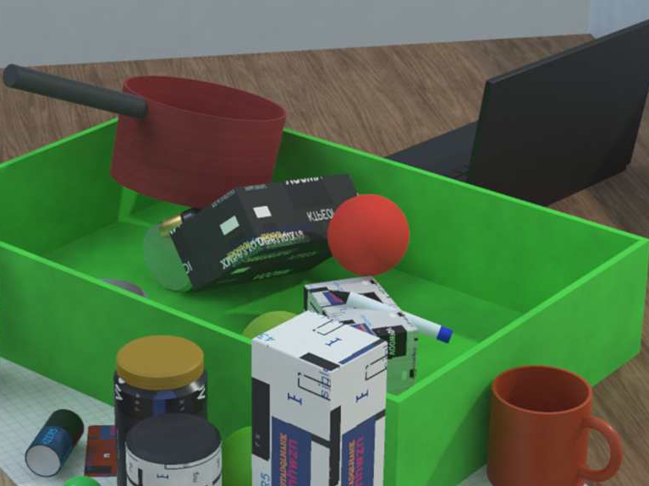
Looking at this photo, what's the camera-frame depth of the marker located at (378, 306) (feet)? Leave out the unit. 5.8
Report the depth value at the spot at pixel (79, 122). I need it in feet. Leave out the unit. 7.8
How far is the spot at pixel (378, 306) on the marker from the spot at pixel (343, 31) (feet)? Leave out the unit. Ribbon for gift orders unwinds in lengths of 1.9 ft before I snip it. 8.8
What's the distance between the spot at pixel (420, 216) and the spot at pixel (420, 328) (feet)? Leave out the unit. 0.7
